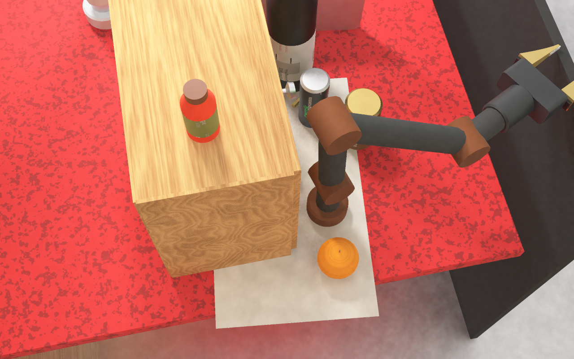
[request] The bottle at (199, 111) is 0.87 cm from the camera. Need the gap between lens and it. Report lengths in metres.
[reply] 0.87 cm can't be right. It looks like about 0.87 meters.
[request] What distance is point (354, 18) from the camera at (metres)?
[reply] Depth: 1.384 meters.
